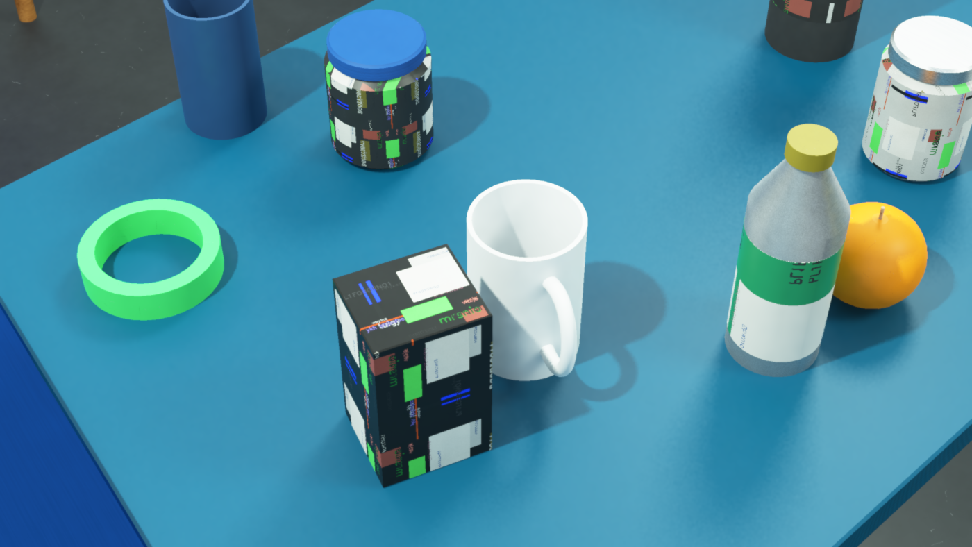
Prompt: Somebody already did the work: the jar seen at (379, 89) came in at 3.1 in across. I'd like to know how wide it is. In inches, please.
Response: 3.1

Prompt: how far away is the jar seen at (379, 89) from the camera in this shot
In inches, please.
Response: 42.9

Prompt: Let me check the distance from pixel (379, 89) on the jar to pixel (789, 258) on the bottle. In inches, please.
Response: 13.4

